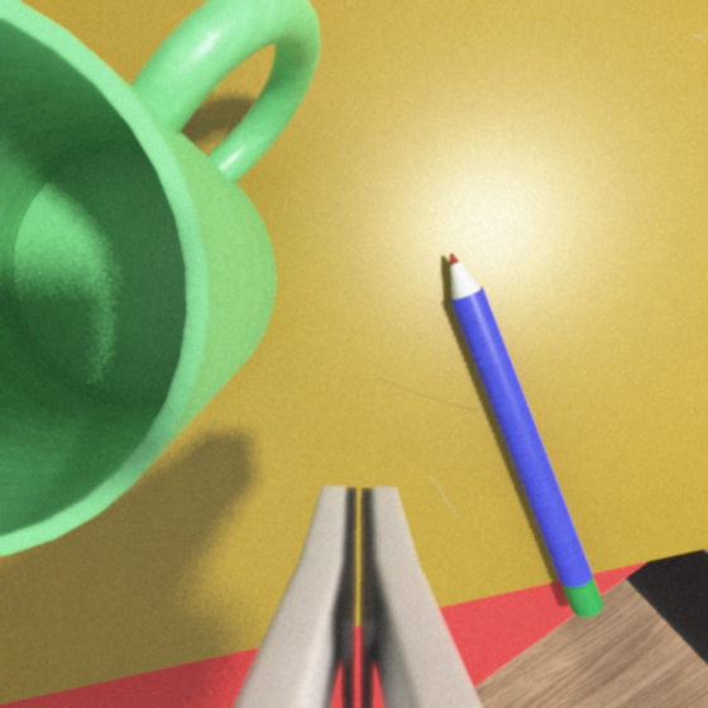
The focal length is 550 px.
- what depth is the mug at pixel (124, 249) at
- 6.8 inches.
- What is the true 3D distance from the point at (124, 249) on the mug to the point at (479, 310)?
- 4.4 inches.
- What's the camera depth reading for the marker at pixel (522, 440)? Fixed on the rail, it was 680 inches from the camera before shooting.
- Roughly 7.1 inches. The 680 inches figure must have the wrong number or unit.
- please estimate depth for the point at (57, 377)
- 6.7 inches.
